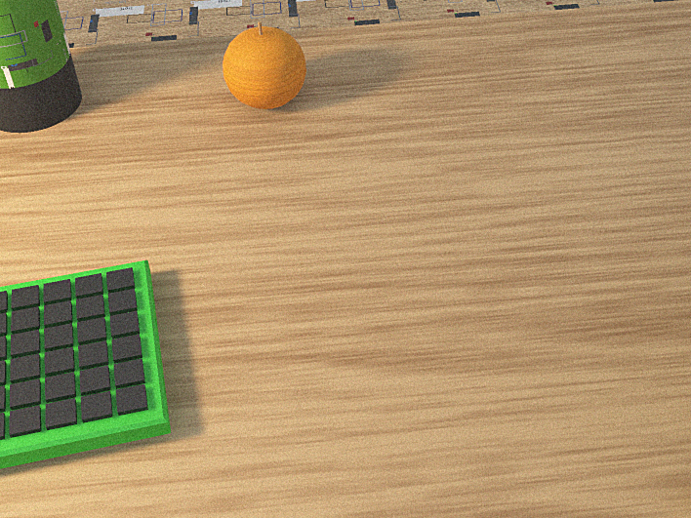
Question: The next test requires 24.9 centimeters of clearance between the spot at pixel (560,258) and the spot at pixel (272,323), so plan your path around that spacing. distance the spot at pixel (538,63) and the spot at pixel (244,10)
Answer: approx 146.4 centimeters

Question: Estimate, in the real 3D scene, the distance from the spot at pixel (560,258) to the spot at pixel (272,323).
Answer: The distance is about 18.7 centimeters.

